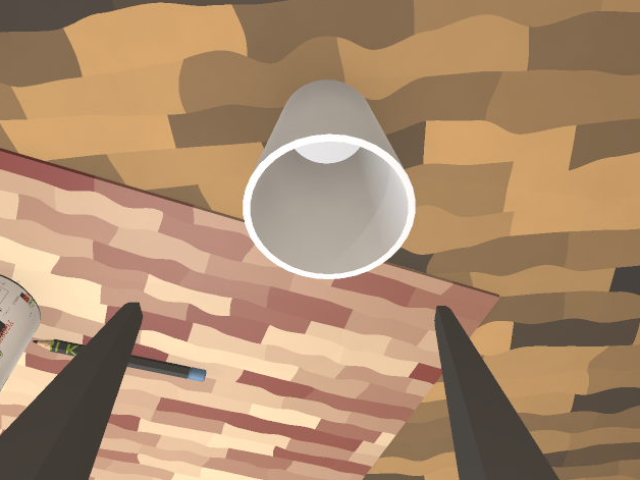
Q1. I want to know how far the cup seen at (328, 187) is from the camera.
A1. approximately 28.8cm

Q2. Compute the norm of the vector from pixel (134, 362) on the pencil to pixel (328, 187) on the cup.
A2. approximately 21.2cm

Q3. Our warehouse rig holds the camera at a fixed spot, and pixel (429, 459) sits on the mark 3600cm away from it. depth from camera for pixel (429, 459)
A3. About 48.6cm, going by the photo. Is 3600cm a typo?

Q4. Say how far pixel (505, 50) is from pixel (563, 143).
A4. approximately 6.7cm

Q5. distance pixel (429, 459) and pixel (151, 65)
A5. approximately 40.2cm

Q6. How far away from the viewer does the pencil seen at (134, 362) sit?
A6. approximately 39.3cm

